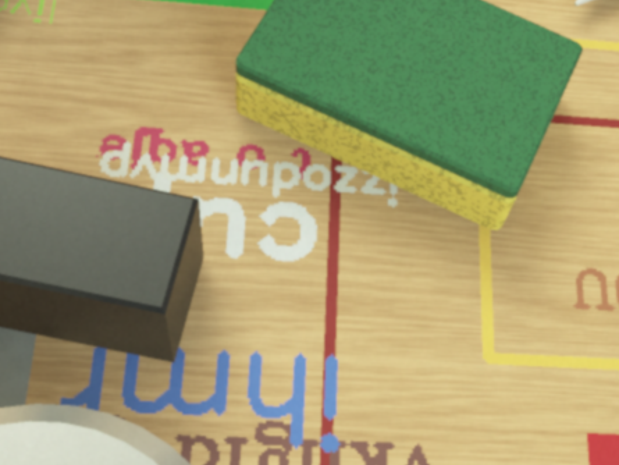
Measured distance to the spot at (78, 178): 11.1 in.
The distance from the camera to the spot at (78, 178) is 11.1 in.
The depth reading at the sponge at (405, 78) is 12.4 in.
